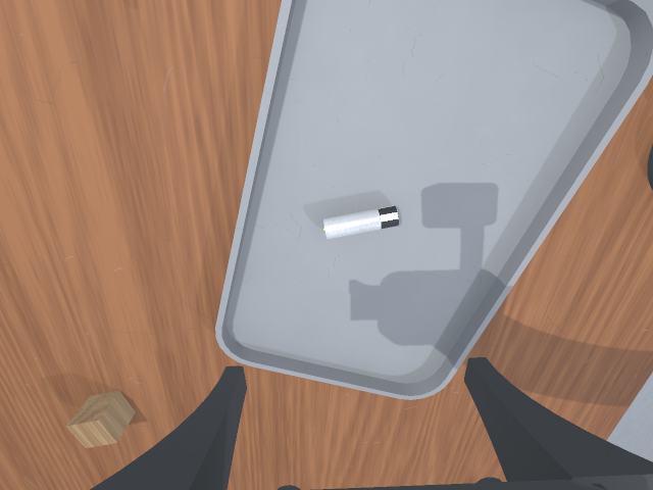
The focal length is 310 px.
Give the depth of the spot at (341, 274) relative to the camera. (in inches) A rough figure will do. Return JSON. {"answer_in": 10}
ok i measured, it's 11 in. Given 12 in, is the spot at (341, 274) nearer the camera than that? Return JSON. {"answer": true}
